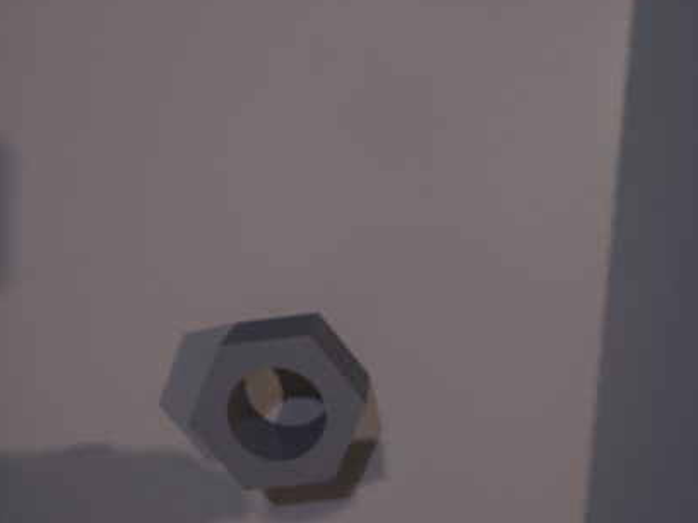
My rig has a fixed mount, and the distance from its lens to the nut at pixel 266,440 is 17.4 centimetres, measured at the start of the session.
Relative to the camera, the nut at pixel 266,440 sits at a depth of 17.4 centimetres.
